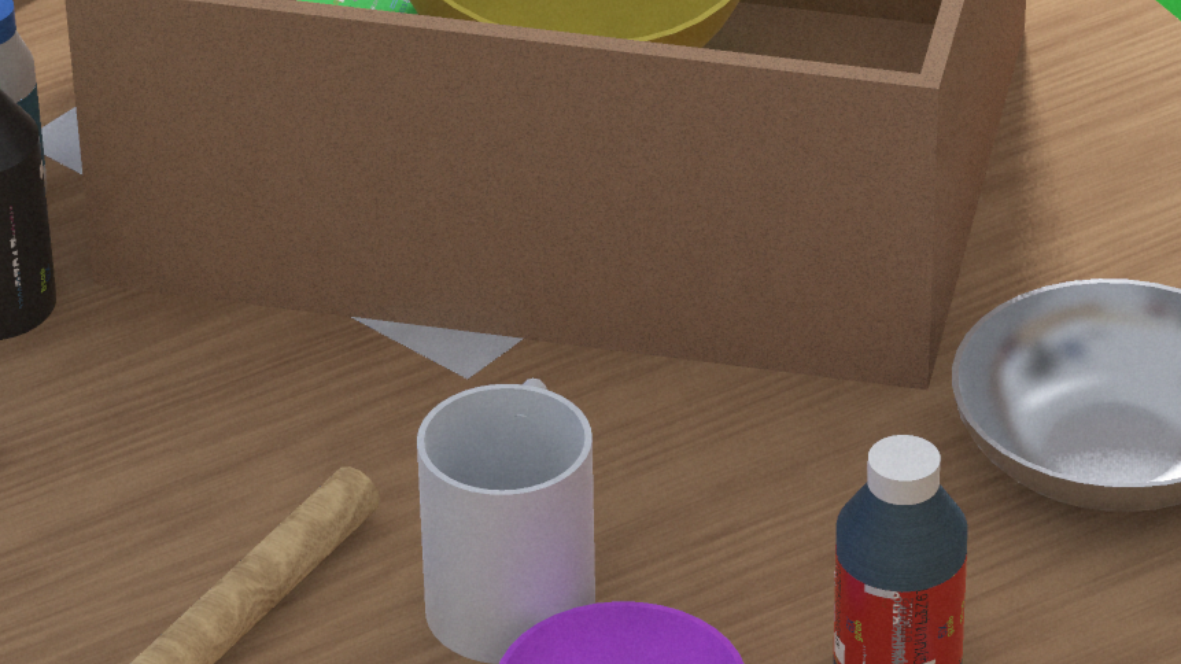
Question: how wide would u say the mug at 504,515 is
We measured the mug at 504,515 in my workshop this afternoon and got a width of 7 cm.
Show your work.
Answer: Real size = 7.0 cm, as given
Answer: 7.0 cm
